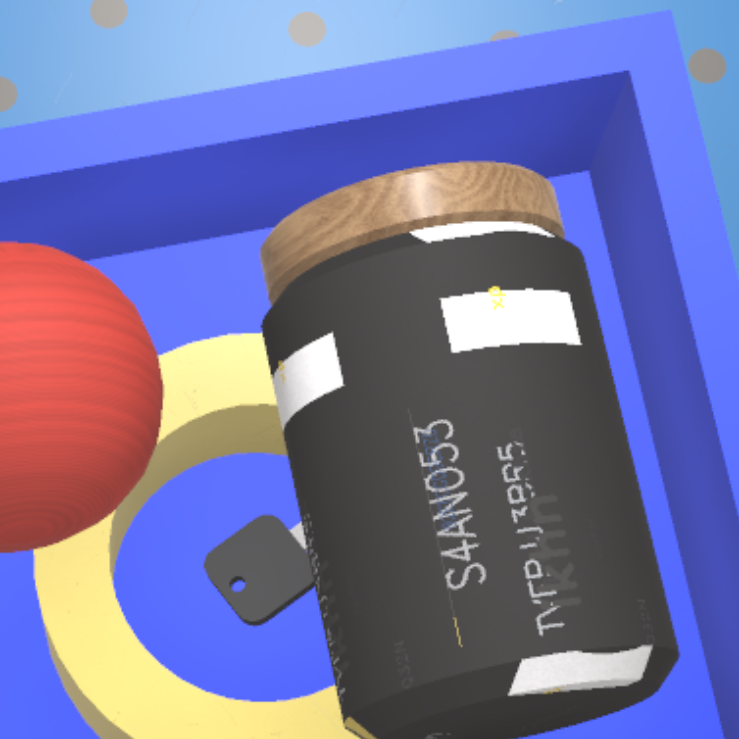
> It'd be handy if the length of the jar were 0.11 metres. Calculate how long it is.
0.136 metres
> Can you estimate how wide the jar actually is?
0.077 metres
